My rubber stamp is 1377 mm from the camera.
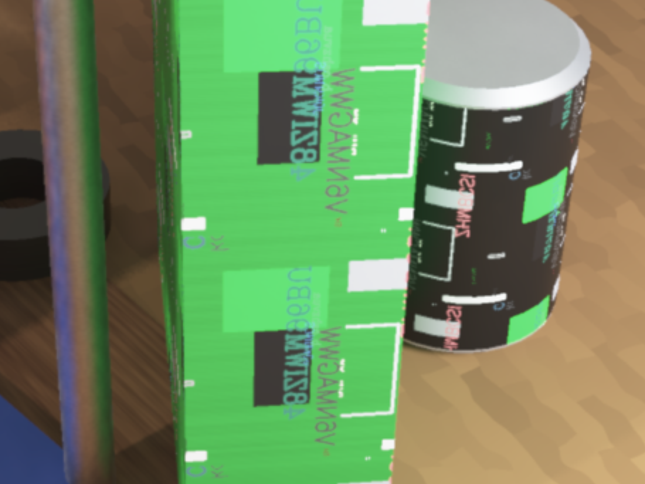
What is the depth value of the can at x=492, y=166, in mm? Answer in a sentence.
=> The camera is 601 mm from the can at x=492, y=166.
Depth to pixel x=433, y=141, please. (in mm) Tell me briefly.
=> Approximately 599 mm.
